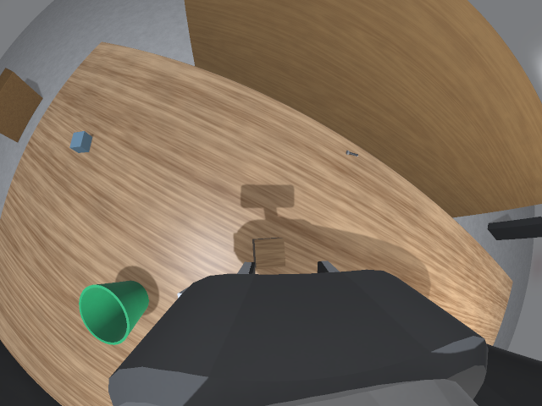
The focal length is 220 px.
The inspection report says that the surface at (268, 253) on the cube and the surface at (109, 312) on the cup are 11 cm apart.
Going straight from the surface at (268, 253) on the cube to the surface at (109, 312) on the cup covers 11 cm.
